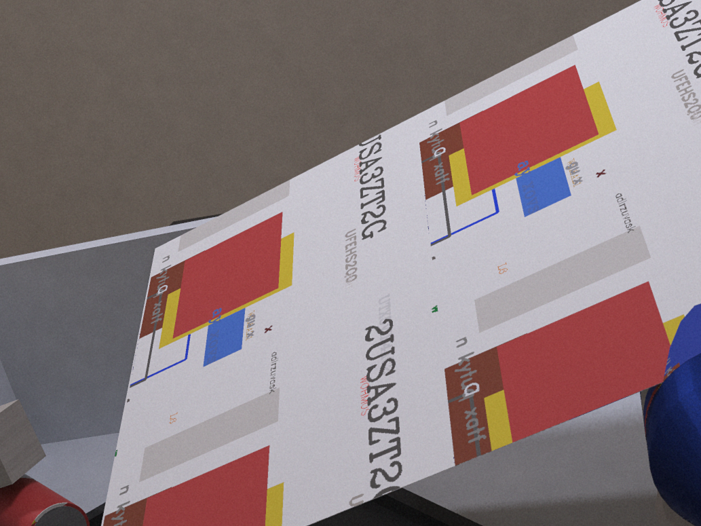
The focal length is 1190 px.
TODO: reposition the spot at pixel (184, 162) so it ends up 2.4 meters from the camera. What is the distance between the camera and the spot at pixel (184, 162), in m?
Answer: 3.208 meters
